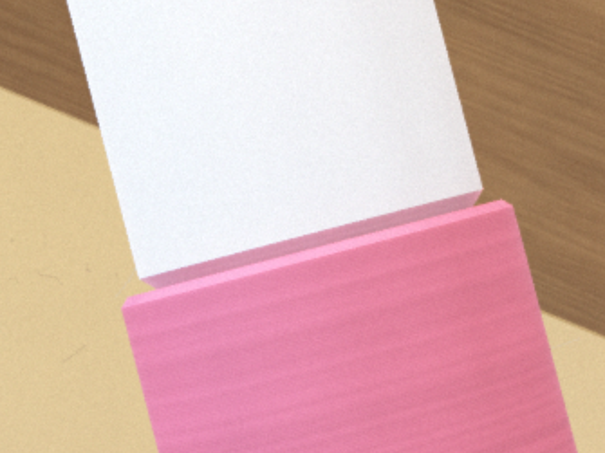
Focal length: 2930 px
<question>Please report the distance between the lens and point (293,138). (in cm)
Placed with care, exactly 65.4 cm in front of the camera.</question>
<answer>65.4</answer>
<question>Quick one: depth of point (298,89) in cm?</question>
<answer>65.4</answer>
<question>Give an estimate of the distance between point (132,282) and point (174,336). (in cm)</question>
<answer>50.9</answer>
